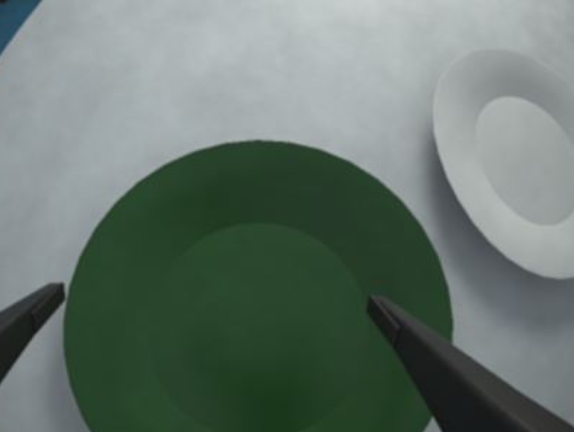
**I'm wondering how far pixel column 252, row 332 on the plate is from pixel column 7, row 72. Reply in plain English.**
334 millimetres or so.

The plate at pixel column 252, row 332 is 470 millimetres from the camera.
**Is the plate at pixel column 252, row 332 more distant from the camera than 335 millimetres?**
Yes.

